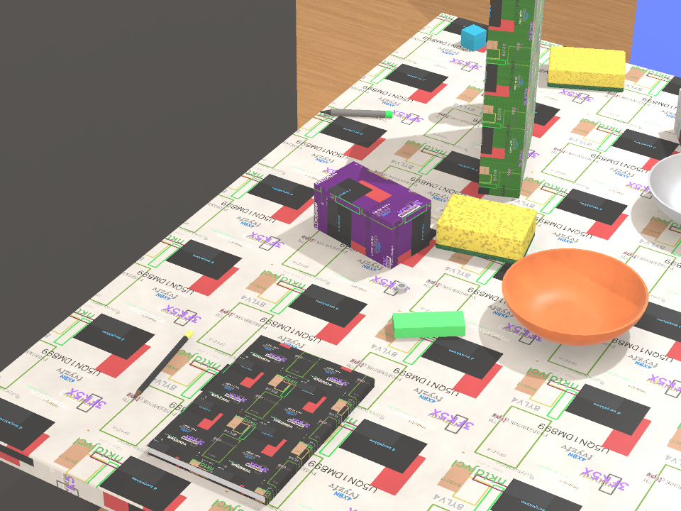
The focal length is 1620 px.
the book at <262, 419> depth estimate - 181 cm
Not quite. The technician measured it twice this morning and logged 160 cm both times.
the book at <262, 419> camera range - 160 cm
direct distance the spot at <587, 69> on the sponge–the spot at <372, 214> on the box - 49 cm
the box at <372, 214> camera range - 181 cm
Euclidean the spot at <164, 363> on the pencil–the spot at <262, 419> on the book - 14 cm
